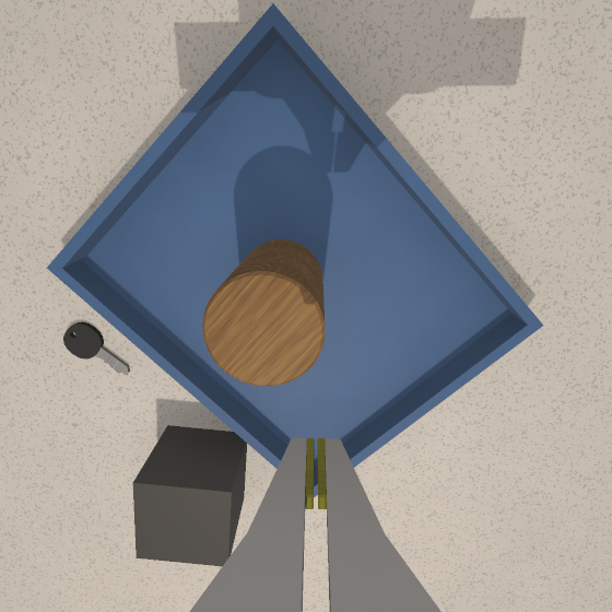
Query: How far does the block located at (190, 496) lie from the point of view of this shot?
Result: Roughly 0.235 m
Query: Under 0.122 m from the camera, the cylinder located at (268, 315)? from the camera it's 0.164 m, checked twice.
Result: No
